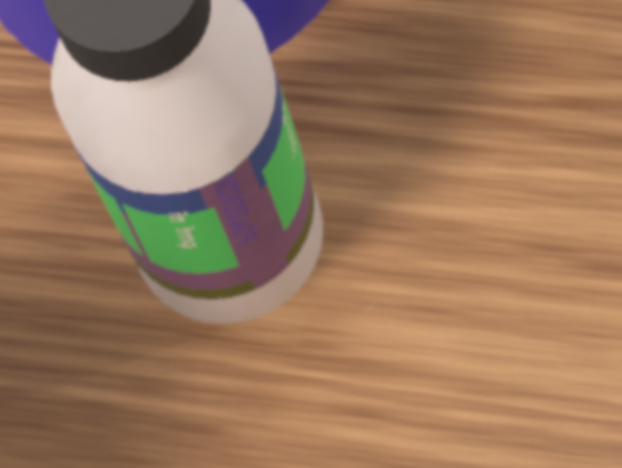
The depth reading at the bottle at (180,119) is 523 millimetres.
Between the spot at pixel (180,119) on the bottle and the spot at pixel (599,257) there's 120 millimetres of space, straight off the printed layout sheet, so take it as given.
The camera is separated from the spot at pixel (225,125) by 511 millimetres.
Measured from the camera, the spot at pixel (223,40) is 504 millimetres away.
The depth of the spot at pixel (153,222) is 539 millimetres.
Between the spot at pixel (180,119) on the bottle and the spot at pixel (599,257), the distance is 120 millimetres.
